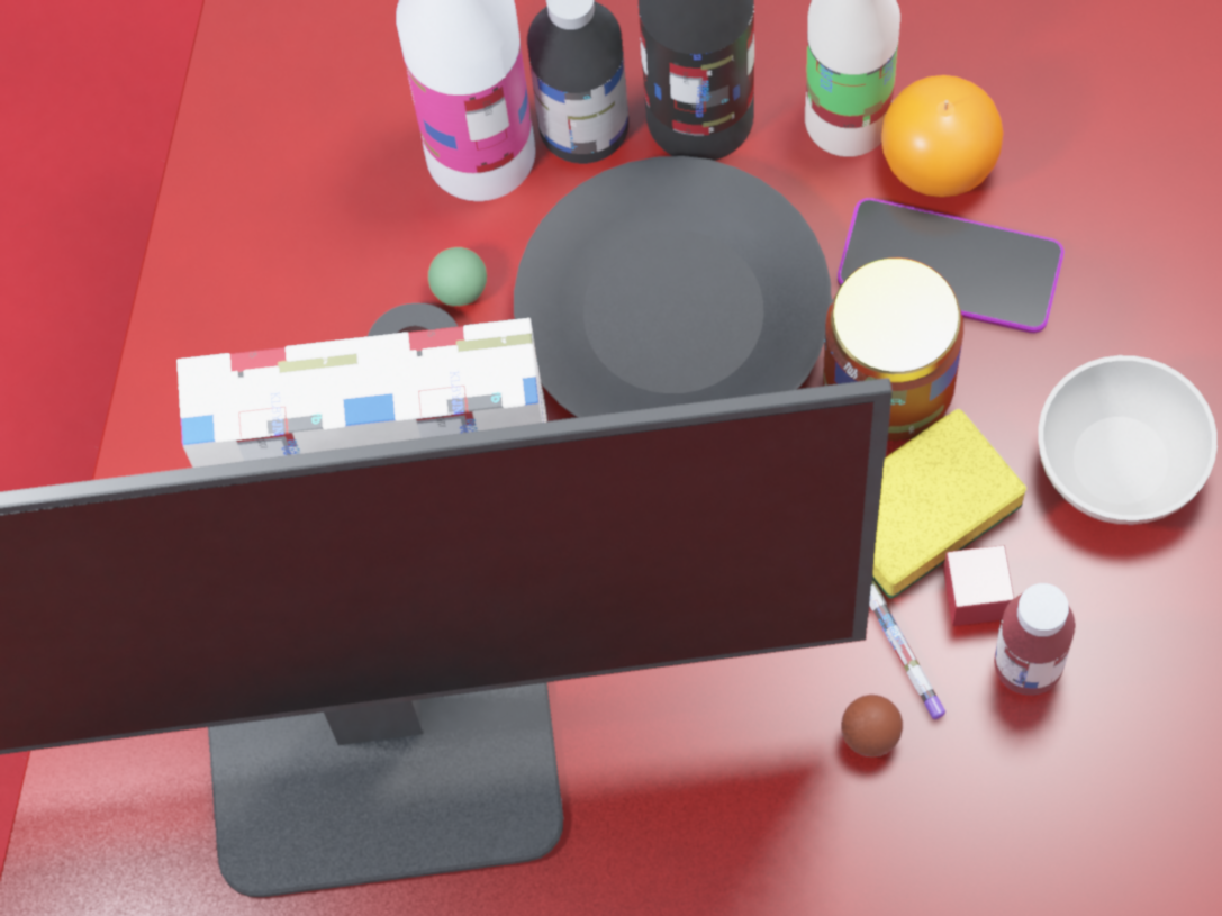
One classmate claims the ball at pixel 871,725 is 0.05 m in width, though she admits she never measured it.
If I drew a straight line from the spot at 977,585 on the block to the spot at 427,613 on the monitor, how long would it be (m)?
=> 0.41 m
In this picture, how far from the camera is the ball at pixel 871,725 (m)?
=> 1.9 m
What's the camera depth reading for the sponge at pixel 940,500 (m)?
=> 1.97 m
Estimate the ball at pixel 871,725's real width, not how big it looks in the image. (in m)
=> 0.04 m
